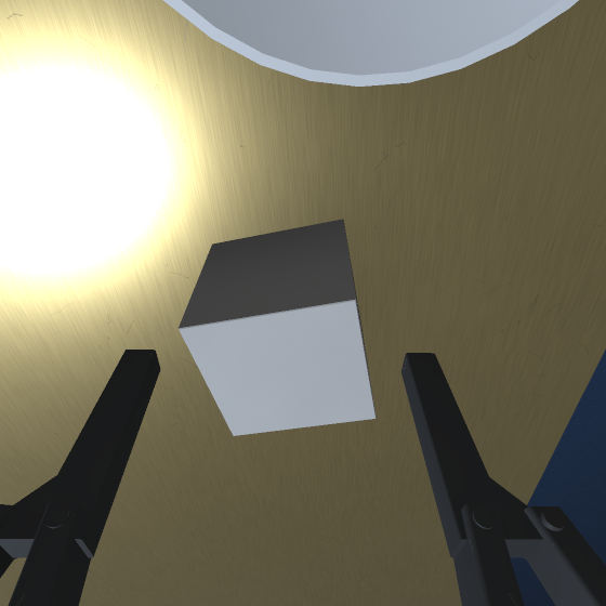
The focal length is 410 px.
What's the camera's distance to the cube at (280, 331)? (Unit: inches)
roughly 5.3 inches

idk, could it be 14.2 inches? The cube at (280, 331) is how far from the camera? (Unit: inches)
roughly 5.3 inches

